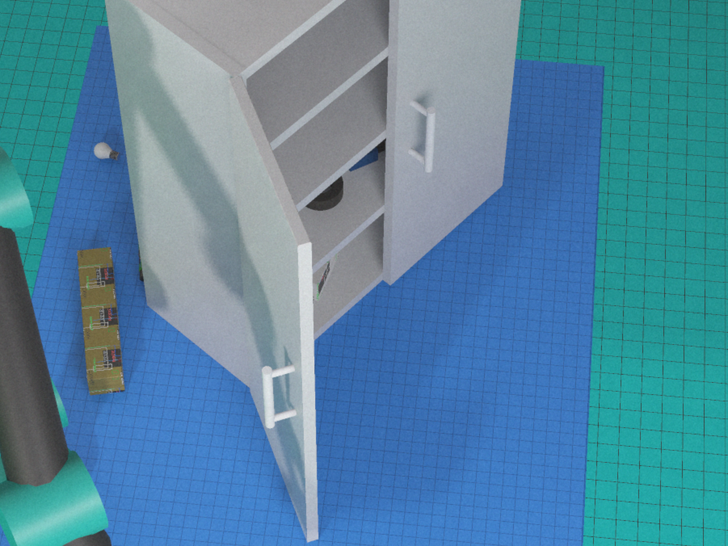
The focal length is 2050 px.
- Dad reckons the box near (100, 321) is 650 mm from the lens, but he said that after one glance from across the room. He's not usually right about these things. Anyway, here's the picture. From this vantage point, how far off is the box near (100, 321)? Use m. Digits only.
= 2.62
